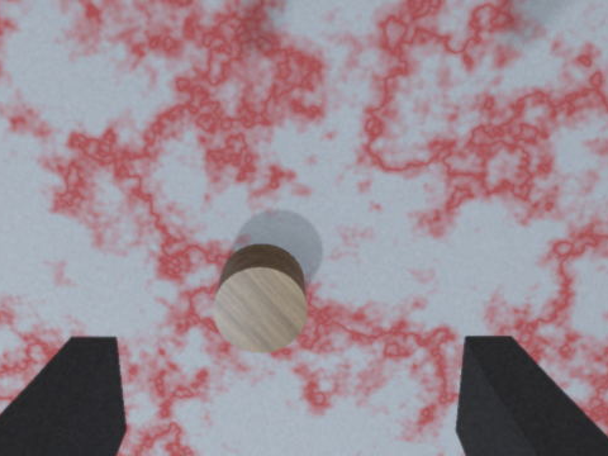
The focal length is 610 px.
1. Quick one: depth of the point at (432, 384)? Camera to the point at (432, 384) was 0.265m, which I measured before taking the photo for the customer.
0.265m.
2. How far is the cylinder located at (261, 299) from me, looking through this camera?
0.222m from the camera.
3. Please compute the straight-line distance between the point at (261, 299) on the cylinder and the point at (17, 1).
Straight line: 0.137m.
